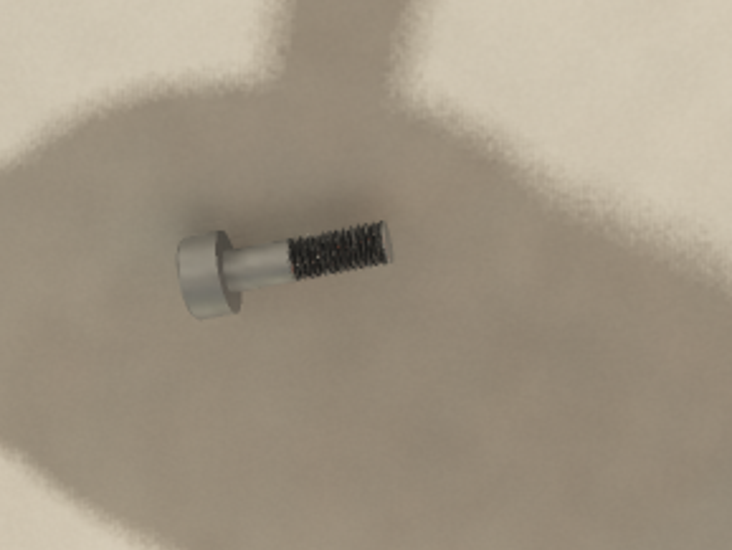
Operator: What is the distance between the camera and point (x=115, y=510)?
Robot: ~229 millimetres
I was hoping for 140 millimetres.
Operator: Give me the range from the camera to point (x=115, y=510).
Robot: ~229 millimetres
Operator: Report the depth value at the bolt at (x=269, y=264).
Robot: ~192 millimetres
